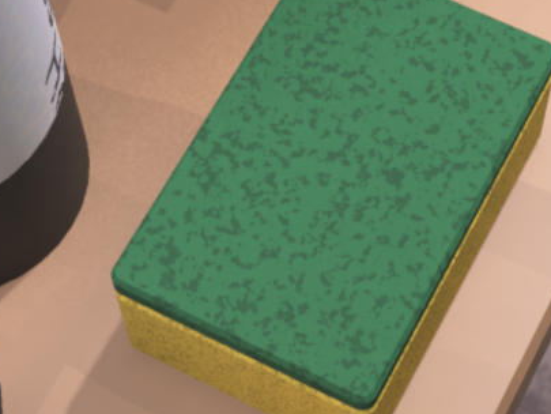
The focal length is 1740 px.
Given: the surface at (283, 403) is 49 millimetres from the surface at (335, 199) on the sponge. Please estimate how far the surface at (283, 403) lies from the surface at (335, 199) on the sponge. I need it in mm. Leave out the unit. 49
